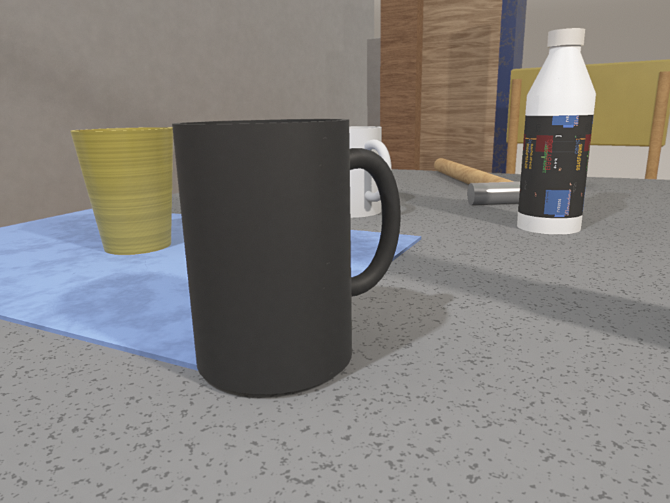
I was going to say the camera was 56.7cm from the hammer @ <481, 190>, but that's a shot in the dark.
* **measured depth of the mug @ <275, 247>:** 19.7cm
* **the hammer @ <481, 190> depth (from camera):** 61cm
